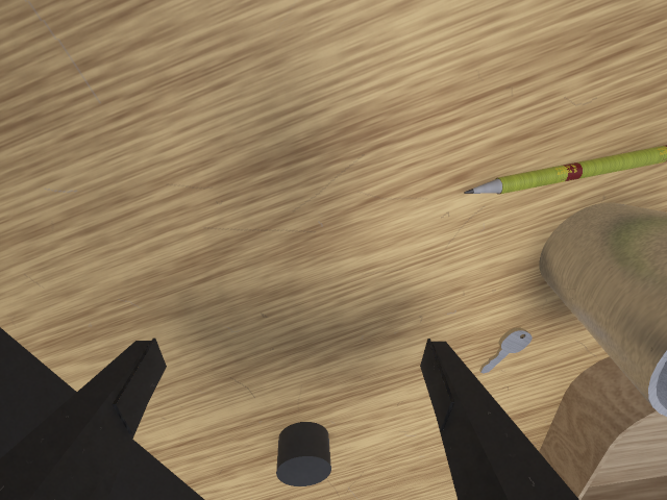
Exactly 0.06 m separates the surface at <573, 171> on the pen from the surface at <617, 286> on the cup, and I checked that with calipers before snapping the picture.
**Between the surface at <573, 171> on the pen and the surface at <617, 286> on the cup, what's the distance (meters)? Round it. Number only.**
0.06

